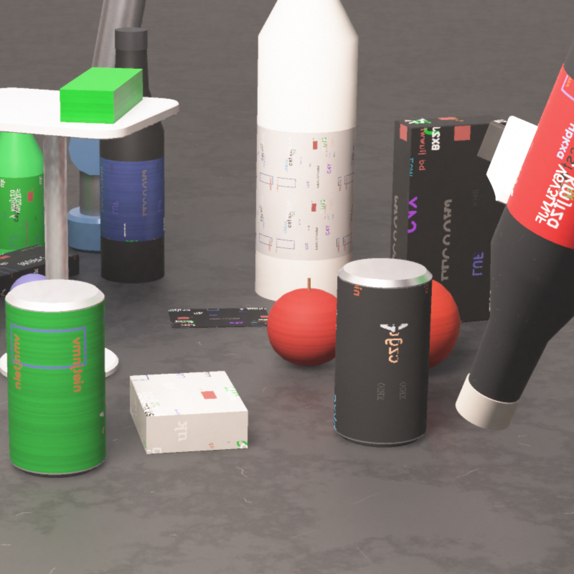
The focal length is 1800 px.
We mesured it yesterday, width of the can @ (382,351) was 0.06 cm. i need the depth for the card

about 1.56 m

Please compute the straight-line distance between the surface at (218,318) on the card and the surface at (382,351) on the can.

about 0.34 m

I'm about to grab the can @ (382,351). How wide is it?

About 0.06 m, going by the photo. Is 0.06 cm a typo?

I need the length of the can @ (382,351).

about 0.13 m

